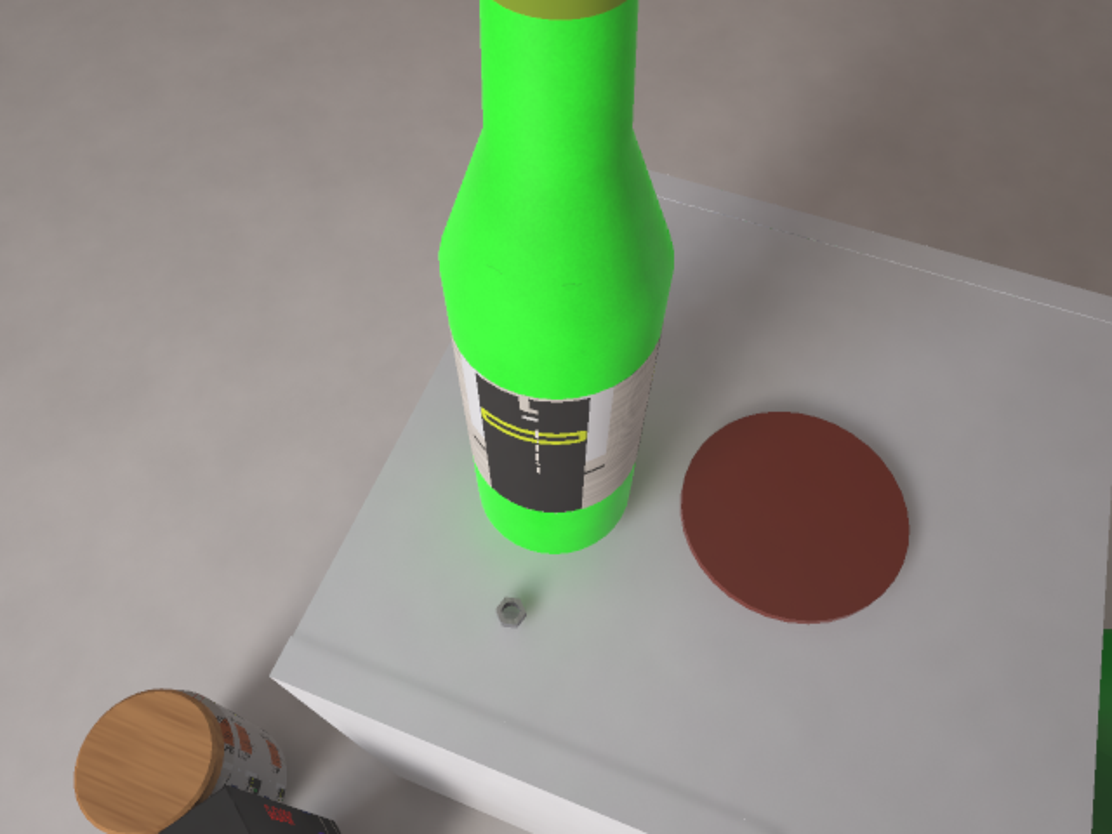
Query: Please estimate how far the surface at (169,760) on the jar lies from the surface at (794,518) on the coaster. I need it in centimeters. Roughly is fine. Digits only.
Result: 34
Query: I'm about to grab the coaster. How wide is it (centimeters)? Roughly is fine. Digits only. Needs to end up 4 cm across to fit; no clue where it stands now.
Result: 9
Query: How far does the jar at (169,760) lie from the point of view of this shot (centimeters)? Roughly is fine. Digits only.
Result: 43
